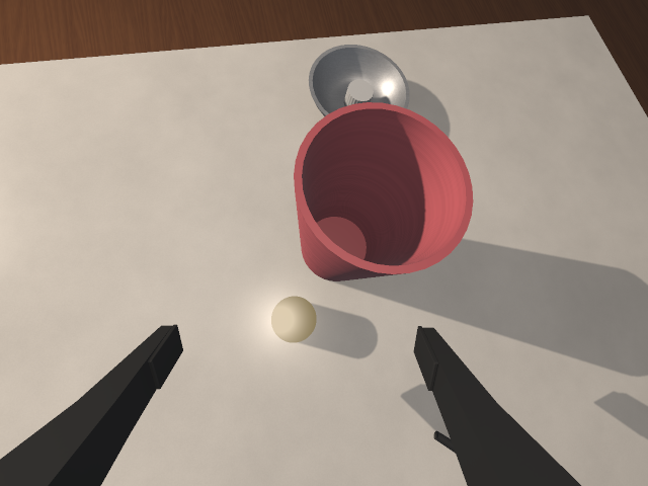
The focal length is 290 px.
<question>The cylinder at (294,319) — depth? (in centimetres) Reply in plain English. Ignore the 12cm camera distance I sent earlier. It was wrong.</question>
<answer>Relative to the camera, the cylinder at (294,319) sits at a depth of 17.3 centimeters.</answer>
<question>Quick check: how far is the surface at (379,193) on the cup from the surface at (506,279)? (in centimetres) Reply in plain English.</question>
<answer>The 3D distance between the surface at (379,193) on the cup and the surface at (506,279) comes to 13.5 centimeters.</answer>
